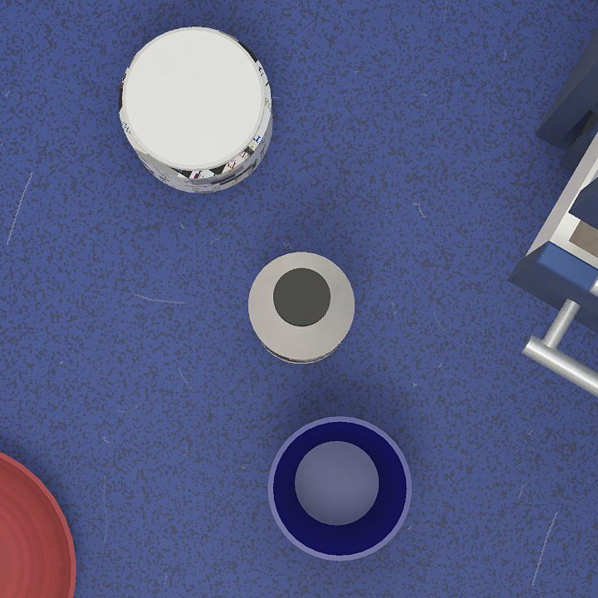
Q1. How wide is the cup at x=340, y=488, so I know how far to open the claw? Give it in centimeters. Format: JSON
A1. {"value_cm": 8}

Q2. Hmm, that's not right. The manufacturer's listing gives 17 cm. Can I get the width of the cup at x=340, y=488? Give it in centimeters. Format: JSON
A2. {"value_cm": 17}

